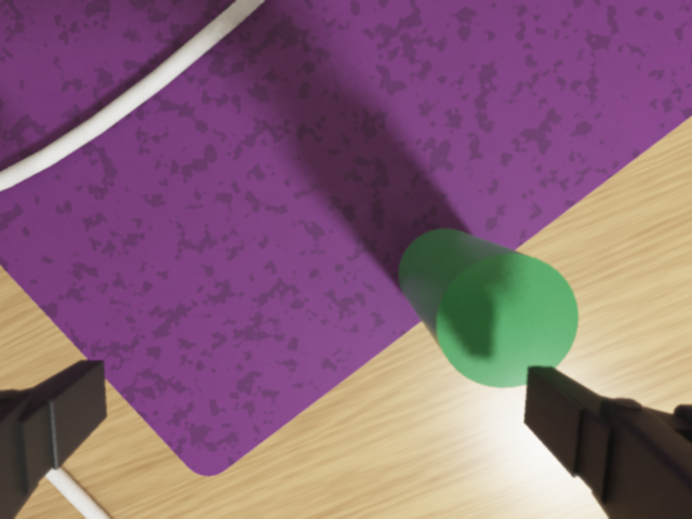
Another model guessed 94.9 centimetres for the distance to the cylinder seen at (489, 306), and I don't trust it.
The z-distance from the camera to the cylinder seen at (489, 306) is 12.6 centimetres.
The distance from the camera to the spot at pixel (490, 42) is 18.2 centimetres.
